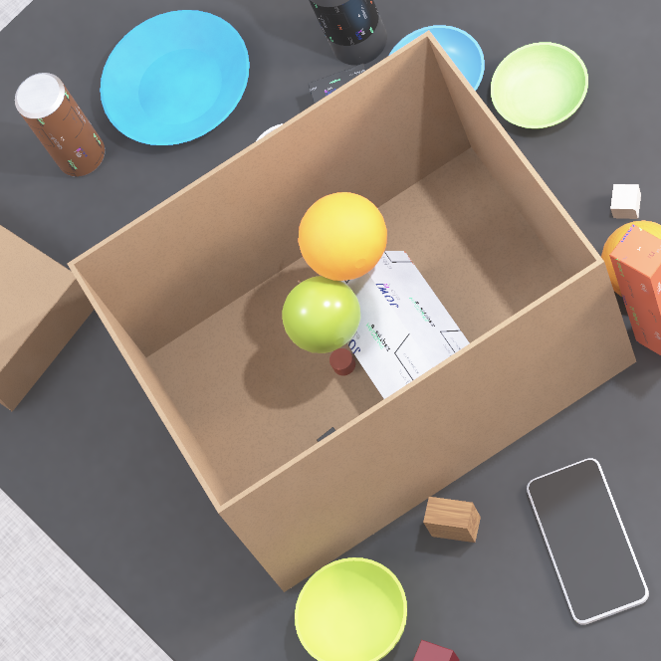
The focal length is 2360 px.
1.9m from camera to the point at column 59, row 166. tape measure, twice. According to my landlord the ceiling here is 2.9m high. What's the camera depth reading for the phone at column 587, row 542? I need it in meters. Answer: 1.7
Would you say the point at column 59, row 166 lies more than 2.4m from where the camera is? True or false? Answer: False
